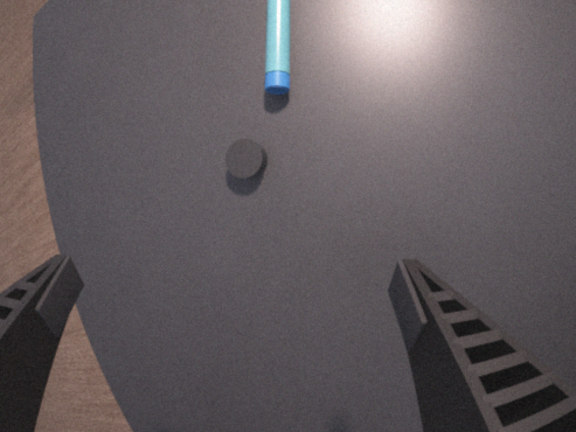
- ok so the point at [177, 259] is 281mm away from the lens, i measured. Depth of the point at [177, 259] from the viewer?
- 281mm.
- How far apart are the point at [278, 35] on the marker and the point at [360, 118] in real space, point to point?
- 93mm.
